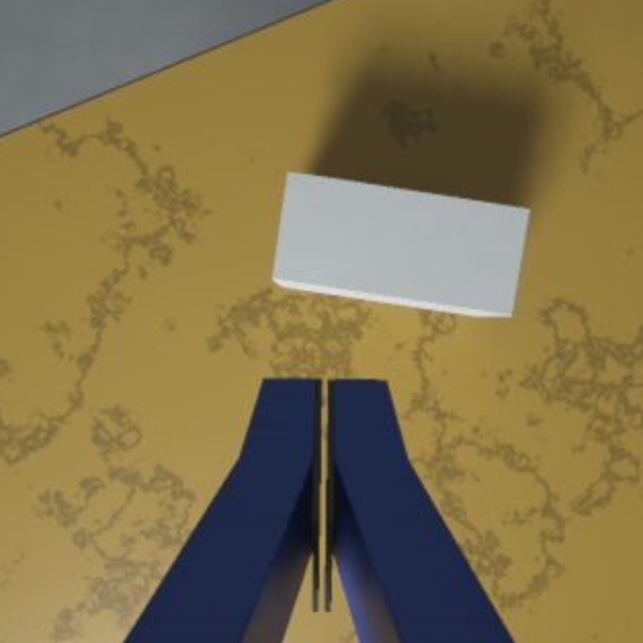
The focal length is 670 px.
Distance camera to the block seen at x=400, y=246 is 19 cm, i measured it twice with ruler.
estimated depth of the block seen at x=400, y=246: 19 cm
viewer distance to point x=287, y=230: 19 cm
